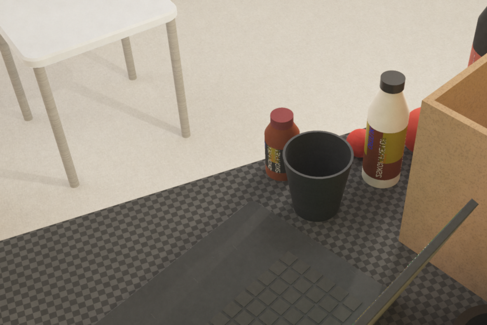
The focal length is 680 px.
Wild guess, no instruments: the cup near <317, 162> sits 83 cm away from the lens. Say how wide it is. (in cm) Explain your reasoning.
Depth: about 81.7 cm
Edge pixels: (284, 166), (345, 184)
Span in the image = sqrt((345 - 284)^2 + (184 - 166)^2) = 64 px
Real span = depth * span in the image / focal length = 81.7 * 64 / 680 = 7.7 cm
